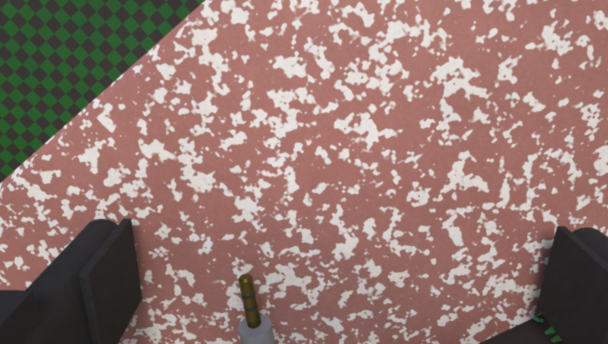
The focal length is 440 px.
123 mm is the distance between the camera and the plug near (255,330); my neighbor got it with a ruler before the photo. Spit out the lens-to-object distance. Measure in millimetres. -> It's 123 mm, as stated.
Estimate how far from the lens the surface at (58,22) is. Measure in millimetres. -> Depth: 960 mm.
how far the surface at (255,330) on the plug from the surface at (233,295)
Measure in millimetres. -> 12 mm
